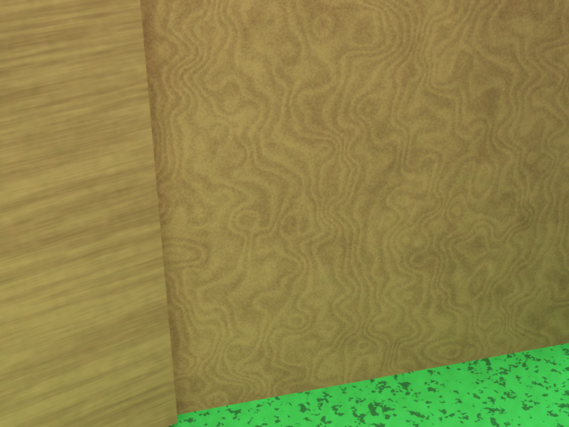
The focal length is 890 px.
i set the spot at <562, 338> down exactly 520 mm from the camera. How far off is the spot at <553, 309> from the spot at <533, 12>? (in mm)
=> 177
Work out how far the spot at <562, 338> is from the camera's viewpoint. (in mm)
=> 520
